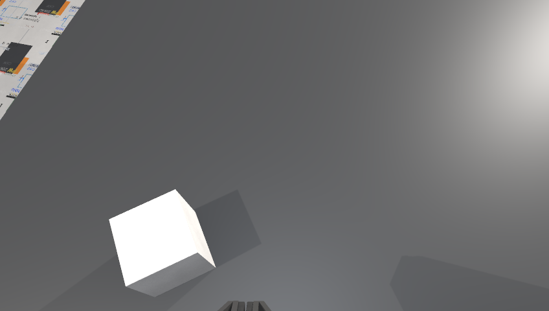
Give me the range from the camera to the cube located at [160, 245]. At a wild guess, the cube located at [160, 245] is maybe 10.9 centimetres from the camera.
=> about 19.9 centimetres
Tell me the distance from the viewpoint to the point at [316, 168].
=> about 25.2 centimetres
